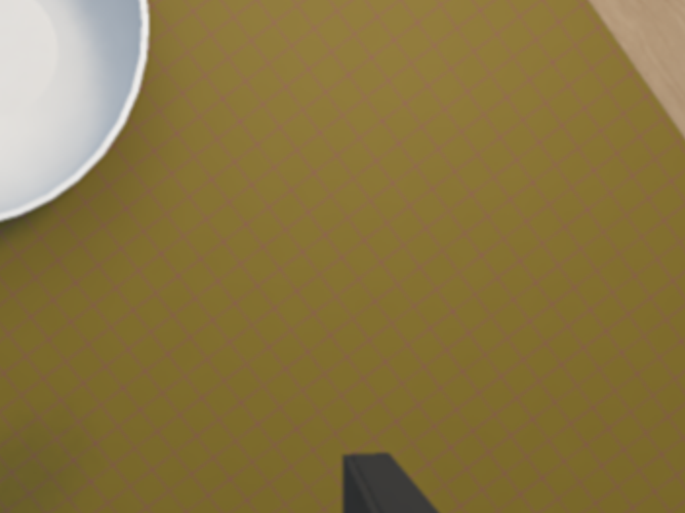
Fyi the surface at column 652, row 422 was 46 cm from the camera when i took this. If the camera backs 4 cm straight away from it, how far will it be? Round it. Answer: 50 cm
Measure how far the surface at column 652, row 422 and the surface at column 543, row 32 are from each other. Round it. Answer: 25 cm
